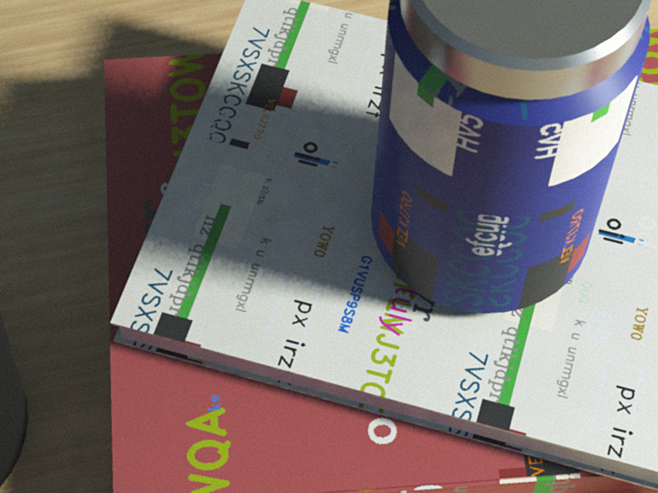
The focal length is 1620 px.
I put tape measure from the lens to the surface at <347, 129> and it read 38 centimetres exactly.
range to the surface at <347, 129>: 38 centimetres
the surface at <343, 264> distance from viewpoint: 36 centimetres
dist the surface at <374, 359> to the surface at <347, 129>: 6 centimetres
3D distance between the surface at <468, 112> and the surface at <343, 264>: 8 centimetres
